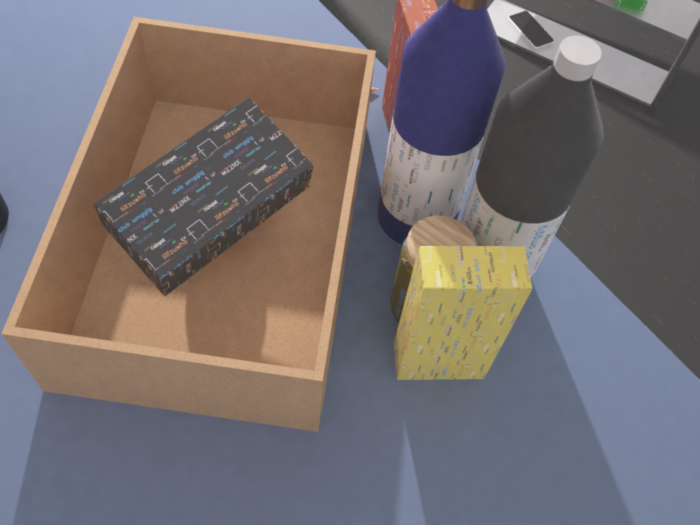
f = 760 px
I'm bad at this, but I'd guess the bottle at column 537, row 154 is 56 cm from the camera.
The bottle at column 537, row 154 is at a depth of 59 cm.
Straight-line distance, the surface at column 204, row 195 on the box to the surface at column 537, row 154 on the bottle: 29 cm.
